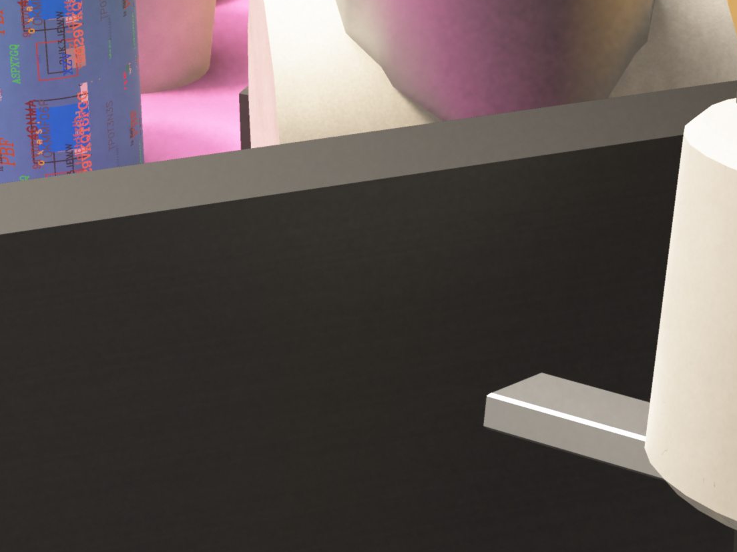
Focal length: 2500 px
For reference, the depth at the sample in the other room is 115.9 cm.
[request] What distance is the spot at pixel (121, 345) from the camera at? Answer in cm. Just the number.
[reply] 42.3
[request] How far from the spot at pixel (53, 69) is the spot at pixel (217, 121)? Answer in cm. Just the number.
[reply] 12.1
